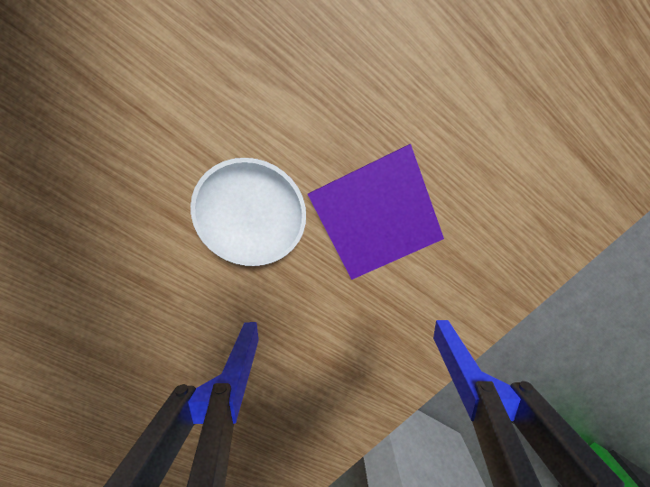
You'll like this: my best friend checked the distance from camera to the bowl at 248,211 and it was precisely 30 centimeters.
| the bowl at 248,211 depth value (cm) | 30 |
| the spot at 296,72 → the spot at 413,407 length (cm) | 41 |
